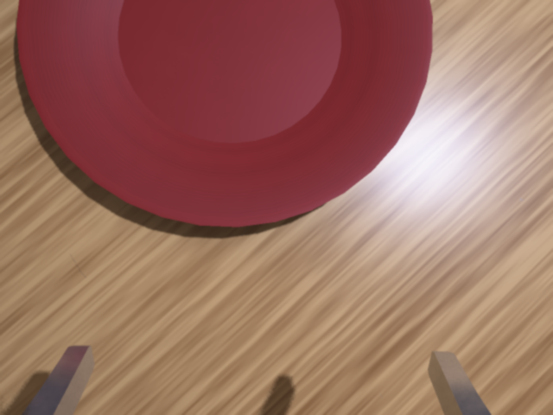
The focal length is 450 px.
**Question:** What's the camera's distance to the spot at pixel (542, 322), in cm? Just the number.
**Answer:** 24.4

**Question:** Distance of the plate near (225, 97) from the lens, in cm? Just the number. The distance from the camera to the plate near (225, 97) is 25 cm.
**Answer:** 25

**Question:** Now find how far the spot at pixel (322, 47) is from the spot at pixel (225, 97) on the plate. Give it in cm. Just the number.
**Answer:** 6.2

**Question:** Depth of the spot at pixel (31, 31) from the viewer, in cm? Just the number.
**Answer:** 23.4

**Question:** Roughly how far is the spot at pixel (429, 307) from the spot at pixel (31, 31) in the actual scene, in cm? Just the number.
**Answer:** 25.6

